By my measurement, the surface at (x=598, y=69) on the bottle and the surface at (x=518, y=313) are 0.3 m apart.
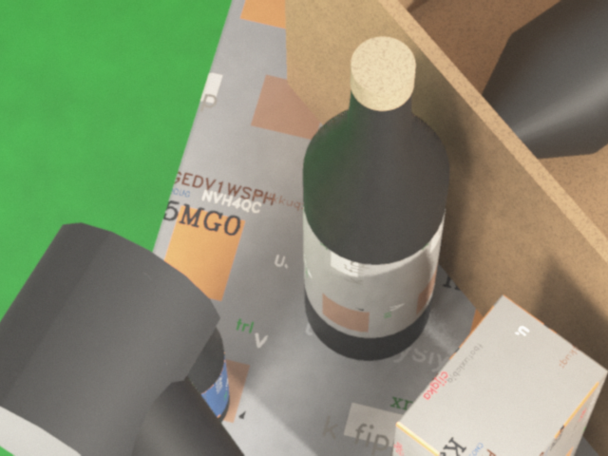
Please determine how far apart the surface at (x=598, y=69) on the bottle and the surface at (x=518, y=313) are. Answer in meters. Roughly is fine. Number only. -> 0.3
